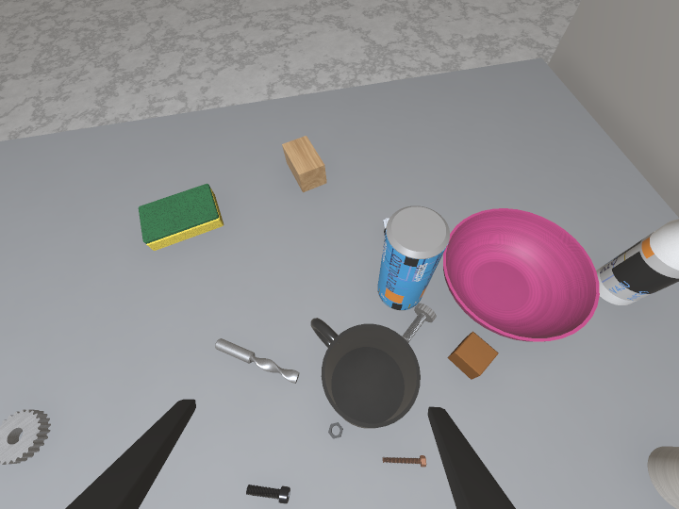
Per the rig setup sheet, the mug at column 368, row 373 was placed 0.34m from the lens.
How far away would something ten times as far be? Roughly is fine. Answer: That would be 3.4m.
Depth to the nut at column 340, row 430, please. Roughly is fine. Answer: The camera is 0.31m from the nut at column 340, row 430.
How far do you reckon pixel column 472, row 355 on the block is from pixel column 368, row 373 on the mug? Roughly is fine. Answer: Straight line: 0.11m.
